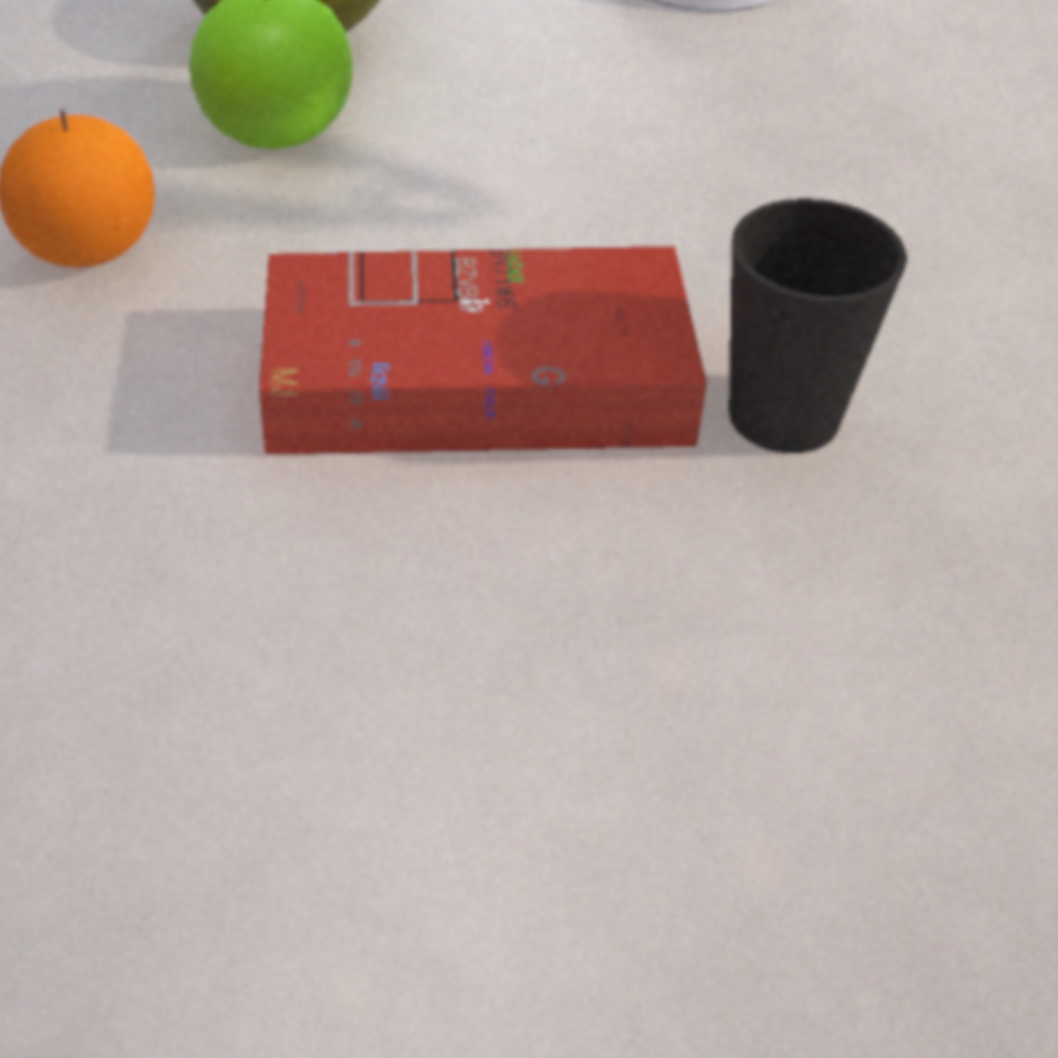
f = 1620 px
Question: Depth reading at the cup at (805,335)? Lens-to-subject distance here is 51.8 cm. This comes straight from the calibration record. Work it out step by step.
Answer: Depth = 51.8 cm, as given
Answer: 51.8 cm
